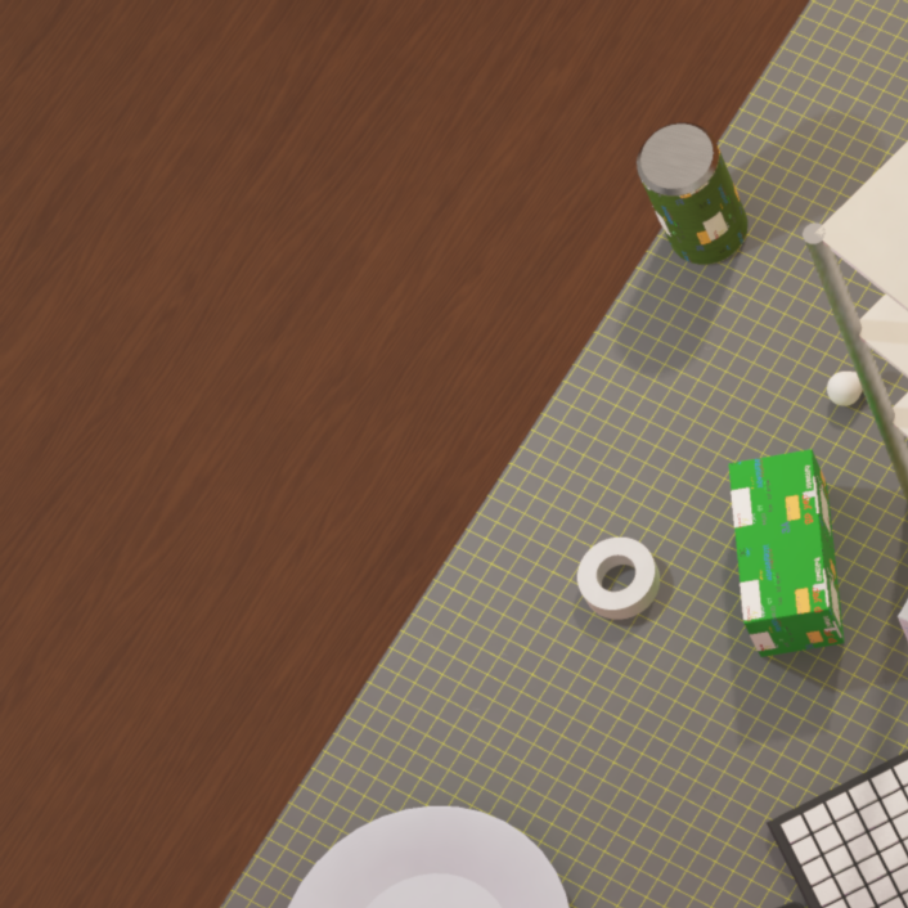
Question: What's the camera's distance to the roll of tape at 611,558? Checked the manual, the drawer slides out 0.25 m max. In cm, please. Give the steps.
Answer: Physical size ≈ 6.1 cm
Endpoints: (584, 597), (652, 559)
Apparent size = √((652 − 584)² + (597 − 559)²) = 78 px
Focal length ≈ 4110 px
Distance from the camera = focal length × physical size / apparent size = 4110 × 6.1 / 78 = 321.4 cm
